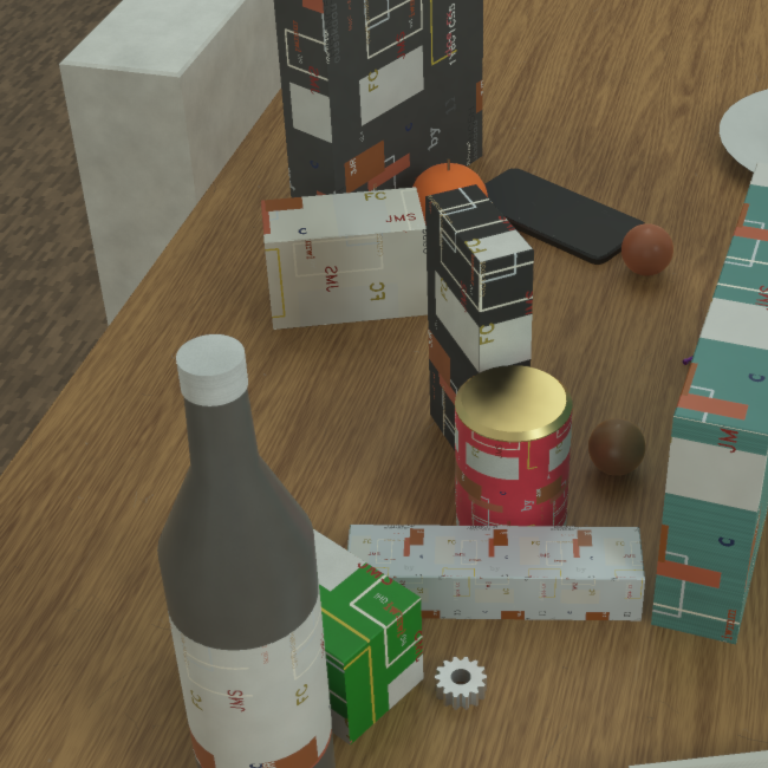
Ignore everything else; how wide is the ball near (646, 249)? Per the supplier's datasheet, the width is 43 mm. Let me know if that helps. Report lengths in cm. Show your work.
Actual span ≈ 4.3 cm (from the question)
There's nothing to calculate: the width is 4.3 cm.
